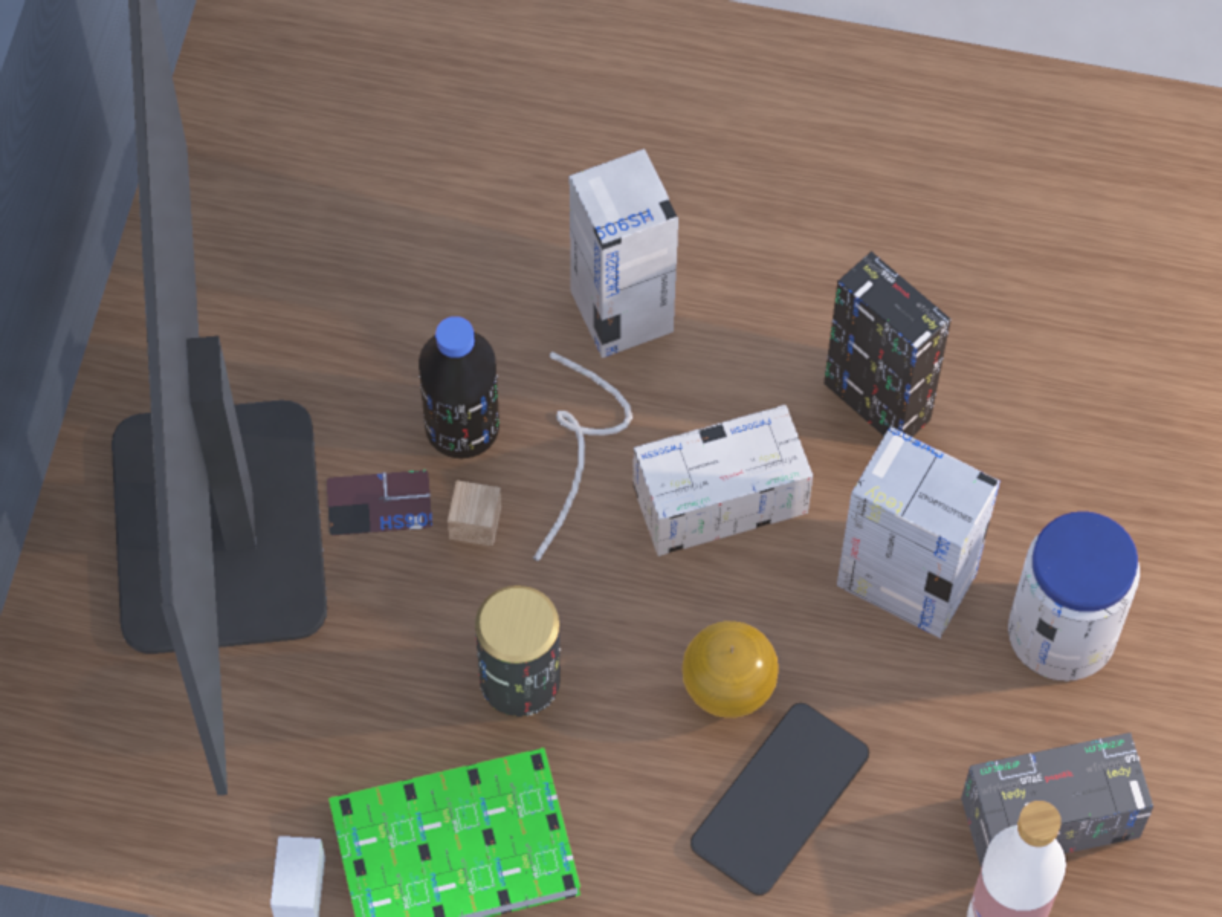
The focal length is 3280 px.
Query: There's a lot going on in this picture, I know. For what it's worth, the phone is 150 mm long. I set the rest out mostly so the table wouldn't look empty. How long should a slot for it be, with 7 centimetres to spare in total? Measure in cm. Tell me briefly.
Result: It works out to 22 centimetres.
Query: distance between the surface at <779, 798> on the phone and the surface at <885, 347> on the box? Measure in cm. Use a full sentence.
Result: A string stretched from the surface at <779, 798> on the phone to the surface at <885, 347> on the box would measure 36 centimetres.
